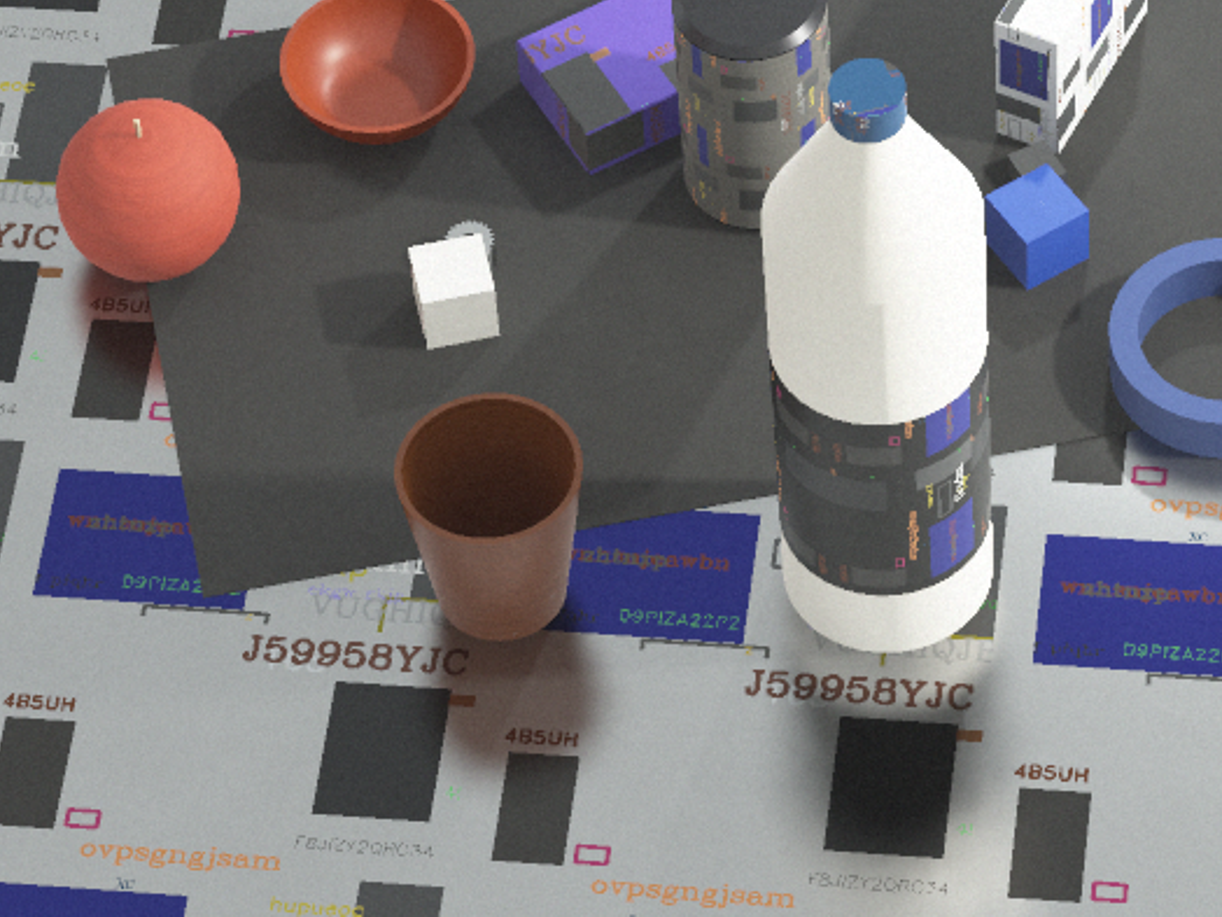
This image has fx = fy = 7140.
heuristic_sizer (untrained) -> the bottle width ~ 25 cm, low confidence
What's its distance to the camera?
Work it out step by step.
Real span ~ 8.6 cm
Opposite edges: (771, 360), (988, 351)
Span in the image = sqrt((988 - 771)**2 + (360 - 351)**2) = 217 px
Depth = focal length * real span / span in the image = 7140 * 8.6 / 217 = 283.0 cm
